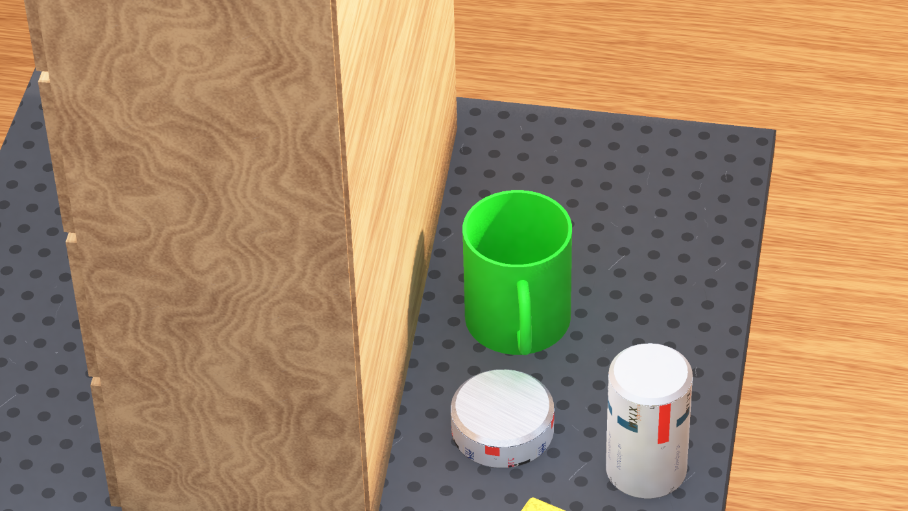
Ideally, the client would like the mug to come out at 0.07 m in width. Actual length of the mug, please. 0.14 m
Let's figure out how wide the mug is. 0.09 m
